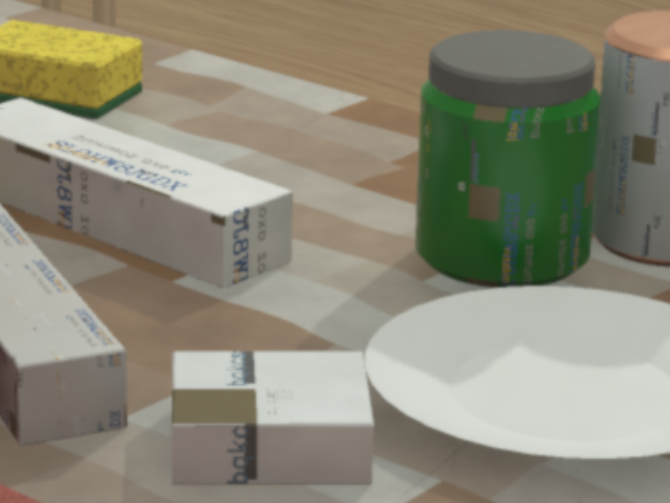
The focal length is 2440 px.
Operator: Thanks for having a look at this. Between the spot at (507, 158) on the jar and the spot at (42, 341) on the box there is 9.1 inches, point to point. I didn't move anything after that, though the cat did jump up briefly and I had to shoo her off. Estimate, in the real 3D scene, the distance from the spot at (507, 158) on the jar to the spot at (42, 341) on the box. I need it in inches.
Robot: 9.1 inches
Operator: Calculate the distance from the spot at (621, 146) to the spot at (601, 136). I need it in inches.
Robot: roughly 0.7 inches
